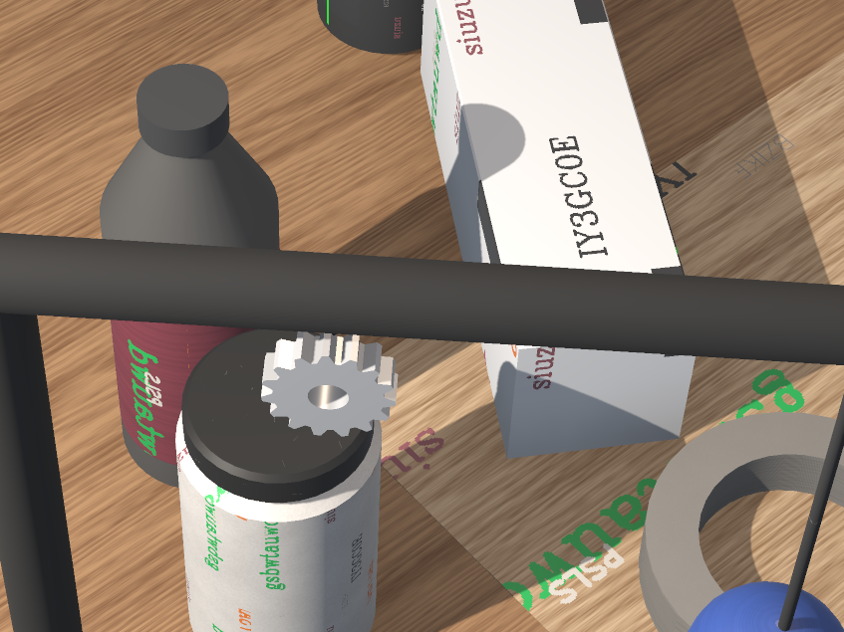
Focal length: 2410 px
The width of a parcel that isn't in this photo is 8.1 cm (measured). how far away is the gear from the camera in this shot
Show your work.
Actual size ~ 2.8 cm
Endpoints: (262, 380), (396, 388)
Apparent size = sqrt((396 - 262)**2 + (388 - 380)**2) = 134 px
Depth = focal length * actual size / apparent size = 2410 * 2.8 / 134 = 50.4 cm
